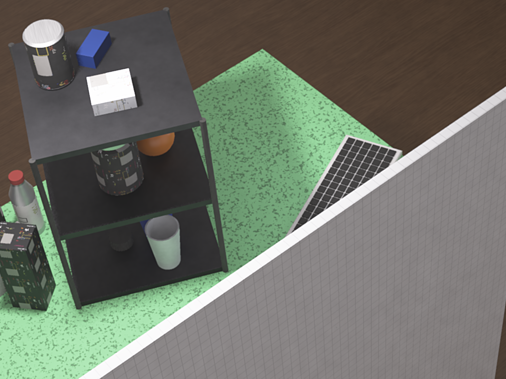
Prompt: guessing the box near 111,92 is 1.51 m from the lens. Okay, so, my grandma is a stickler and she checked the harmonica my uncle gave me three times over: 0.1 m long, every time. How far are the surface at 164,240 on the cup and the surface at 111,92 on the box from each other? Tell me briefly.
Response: Just about 0.35 m.

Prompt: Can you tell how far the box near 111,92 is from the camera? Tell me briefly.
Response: Its depth is about 2.06 m.

